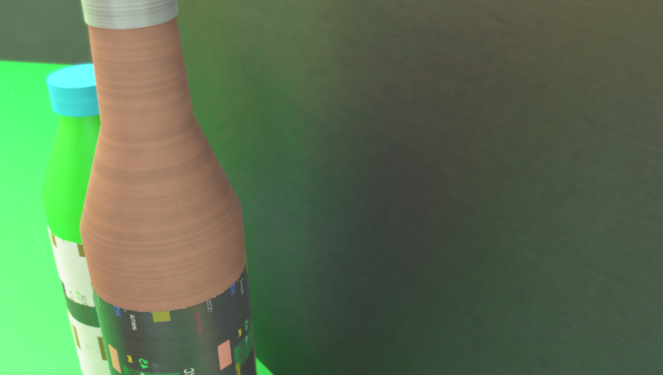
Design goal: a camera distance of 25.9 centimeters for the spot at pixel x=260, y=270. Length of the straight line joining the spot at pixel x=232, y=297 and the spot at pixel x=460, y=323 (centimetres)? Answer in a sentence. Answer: The segment joining the spot at pixel x=232, y=297 and the spot at pixel x=460, y=323 has a length of 8.7 cm.
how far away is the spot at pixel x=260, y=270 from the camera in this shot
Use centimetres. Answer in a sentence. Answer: The distance between the lens and the spot at pixel x=260, y=270 is 37.4 cm.
